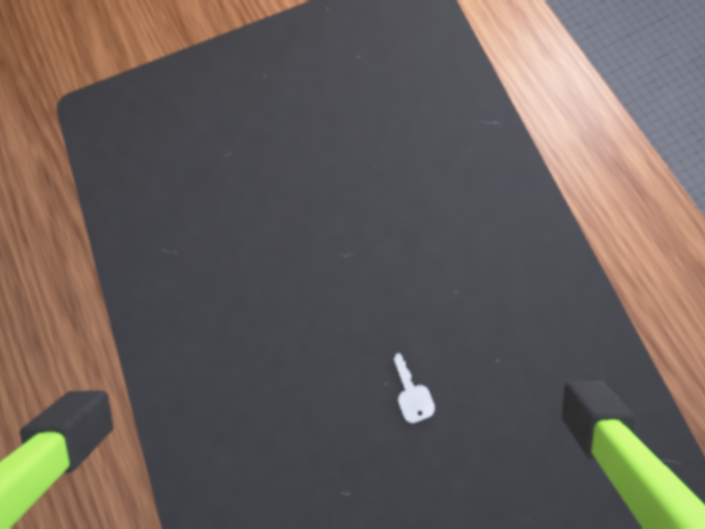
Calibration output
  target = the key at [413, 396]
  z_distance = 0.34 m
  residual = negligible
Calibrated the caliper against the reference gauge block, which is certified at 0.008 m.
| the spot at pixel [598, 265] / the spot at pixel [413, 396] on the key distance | 0.172 m. |
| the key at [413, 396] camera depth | 0.34 m. |
